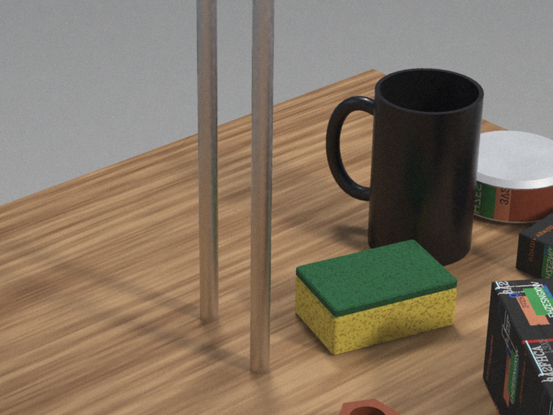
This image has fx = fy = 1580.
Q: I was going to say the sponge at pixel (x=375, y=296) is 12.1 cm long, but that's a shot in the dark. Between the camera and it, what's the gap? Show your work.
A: True size ≈ 10.0 cm
Endpoints: (298, 314), (455, 278)
Size in pixels = √((455 - 298)² + (314 - 278)²) = 161 px
Depth = focal length × true size / size in pixels = 1580 × 10.0 / 161 = 98.1 cm
